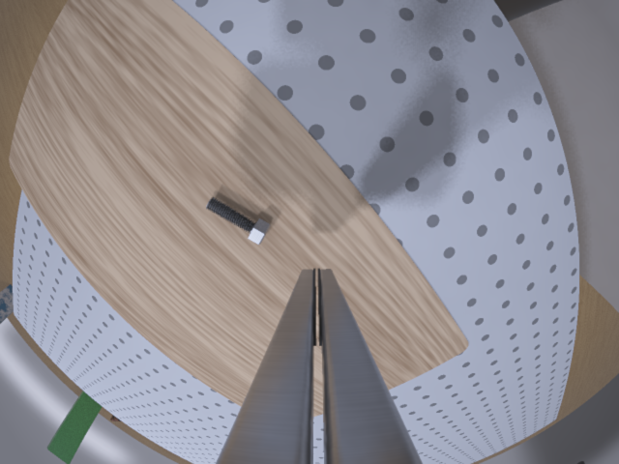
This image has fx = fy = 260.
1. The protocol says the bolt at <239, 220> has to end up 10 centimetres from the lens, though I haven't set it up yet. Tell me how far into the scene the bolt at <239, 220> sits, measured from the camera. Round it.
approximately 14 centimetres
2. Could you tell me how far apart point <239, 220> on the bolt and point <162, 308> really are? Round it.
approximately 12 centimetres
